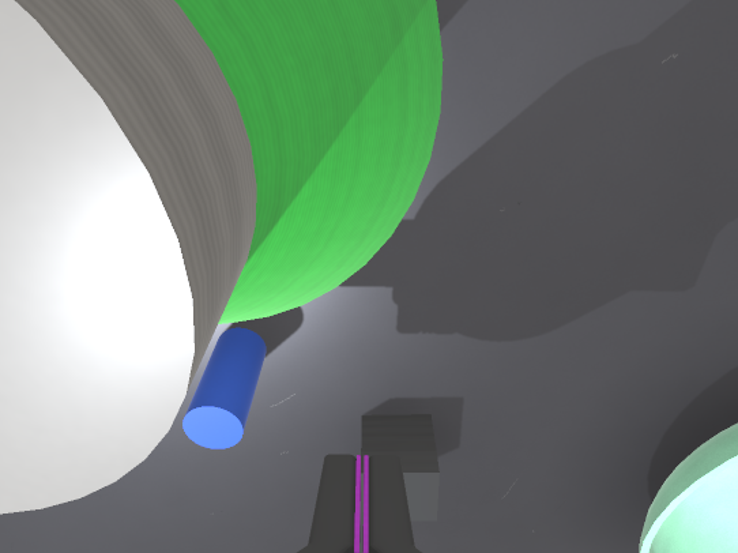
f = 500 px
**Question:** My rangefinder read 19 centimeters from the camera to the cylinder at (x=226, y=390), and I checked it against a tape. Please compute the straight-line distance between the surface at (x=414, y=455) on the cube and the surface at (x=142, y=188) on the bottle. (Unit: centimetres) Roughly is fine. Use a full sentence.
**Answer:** The straight-line distance between the surface at (x=414, y=455) on the cube and the surface at (x=142, y=188) on the bottle is 23 centimeters.

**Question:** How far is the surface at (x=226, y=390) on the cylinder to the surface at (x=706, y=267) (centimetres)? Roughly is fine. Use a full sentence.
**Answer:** Measured in 3D, the distance from the surface at (x=226, y=390) on the cylinder to the surface at (x=706, y=267) is 20 centimeters.

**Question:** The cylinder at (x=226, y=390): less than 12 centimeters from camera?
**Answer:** nope

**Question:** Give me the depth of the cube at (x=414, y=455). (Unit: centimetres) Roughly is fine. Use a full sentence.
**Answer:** Relative to the camera, the cube at (x=414, y=455) sits at a depth of 23 centimeters.

